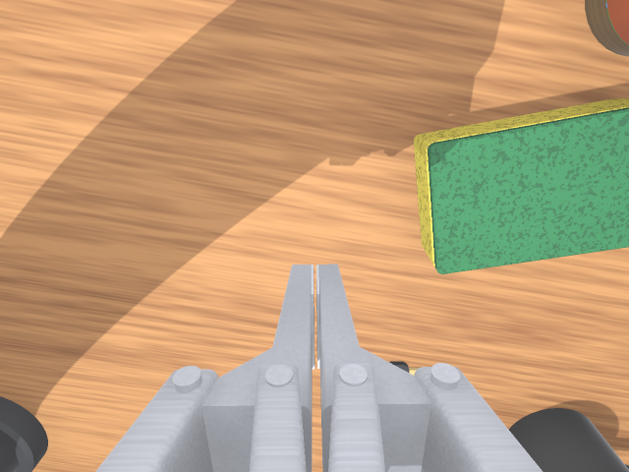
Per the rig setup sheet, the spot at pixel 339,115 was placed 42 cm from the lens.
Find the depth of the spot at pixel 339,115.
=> 42 cm.
